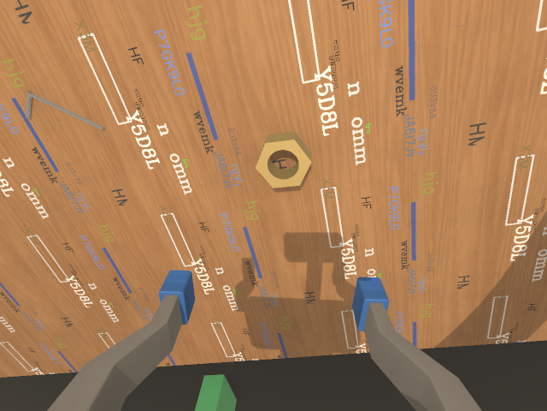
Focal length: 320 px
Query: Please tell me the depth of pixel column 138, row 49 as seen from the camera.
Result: 23 cm.
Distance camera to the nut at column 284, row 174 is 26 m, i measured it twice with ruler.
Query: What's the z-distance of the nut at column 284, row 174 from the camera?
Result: That 26 m doesn't fit this picture. I'd estimate 26 cm.
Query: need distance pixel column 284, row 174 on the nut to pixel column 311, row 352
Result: 25 cm.
